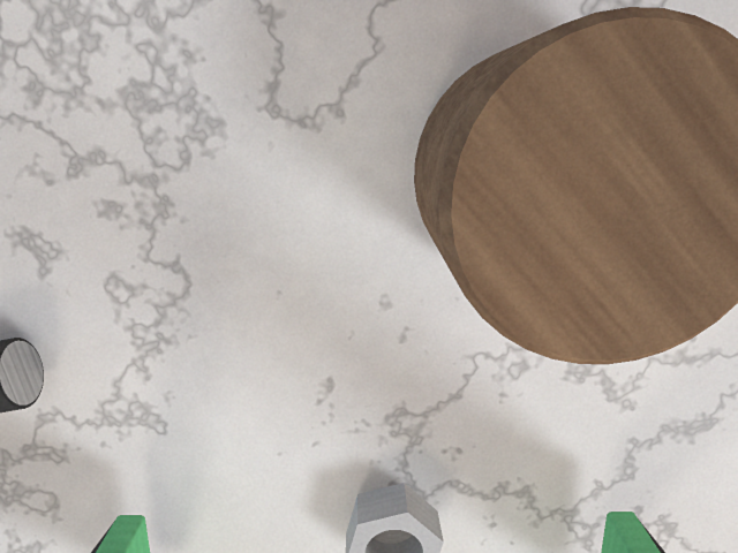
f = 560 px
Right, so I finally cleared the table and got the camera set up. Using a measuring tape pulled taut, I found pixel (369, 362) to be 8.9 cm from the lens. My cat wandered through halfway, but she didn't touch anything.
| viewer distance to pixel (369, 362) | 8.9 cm |
